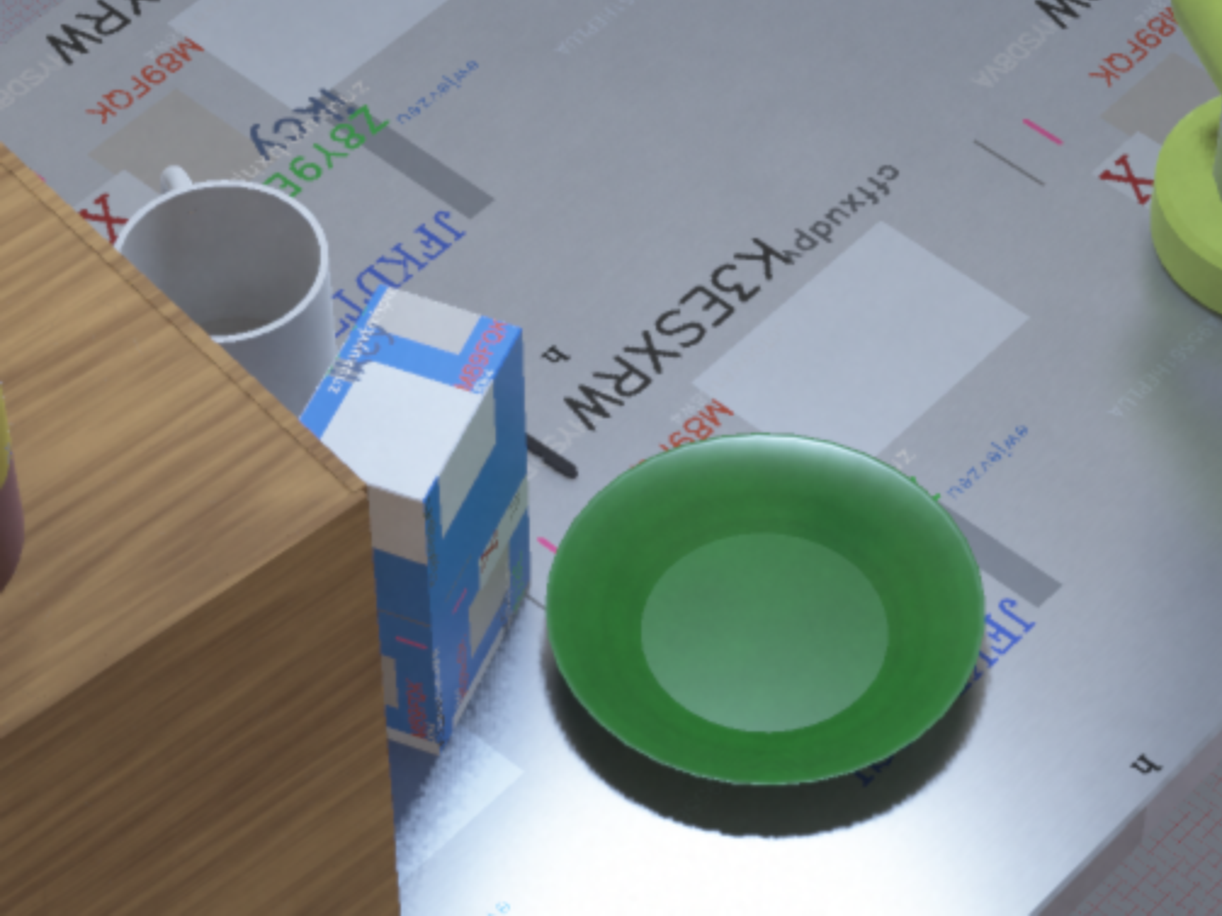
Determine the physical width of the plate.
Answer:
0.18 m
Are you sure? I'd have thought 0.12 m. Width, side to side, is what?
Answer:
0.18 m
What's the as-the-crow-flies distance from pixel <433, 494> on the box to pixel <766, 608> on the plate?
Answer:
0.21 m
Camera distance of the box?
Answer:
1.63 m
